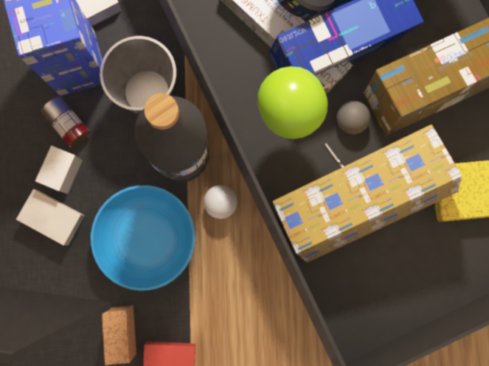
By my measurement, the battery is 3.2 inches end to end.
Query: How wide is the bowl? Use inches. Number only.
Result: 6.3
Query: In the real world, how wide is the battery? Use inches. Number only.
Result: 1.5
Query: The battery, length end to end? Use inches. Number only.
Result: 3.2
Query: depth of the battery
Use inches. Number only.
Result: 42.8
